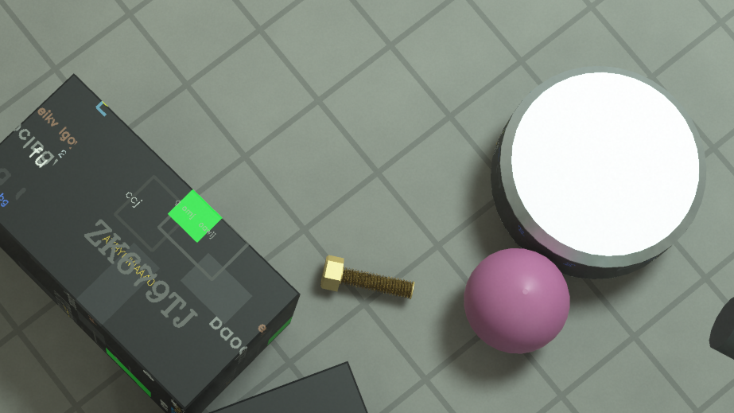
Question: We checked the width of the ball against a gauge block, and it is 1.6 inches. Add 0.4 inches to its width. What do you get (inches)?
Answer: 2 inches

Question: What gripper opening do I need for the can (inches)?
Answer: about 3.2 inches

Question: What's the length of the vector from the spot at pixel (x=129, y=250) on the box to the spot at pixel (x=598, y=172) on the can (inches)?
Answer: about 7.6 inches

